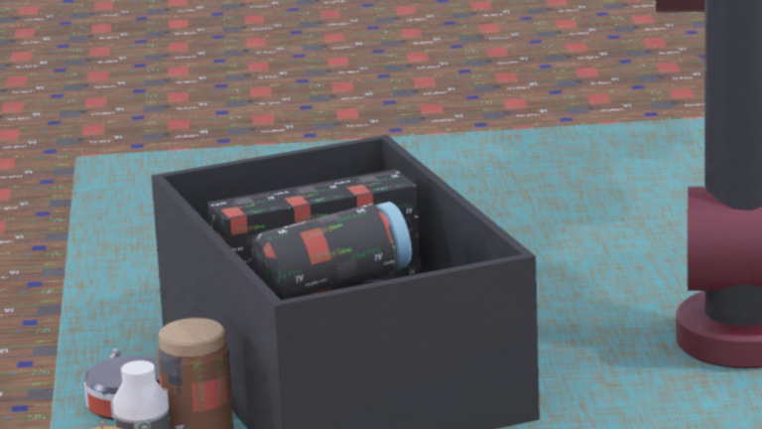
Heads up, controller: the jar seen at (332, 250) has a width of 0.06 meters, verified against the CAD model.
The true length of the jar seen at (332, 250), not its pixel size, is 0.13 meters.
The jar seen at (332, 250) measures 0.06 meters across.
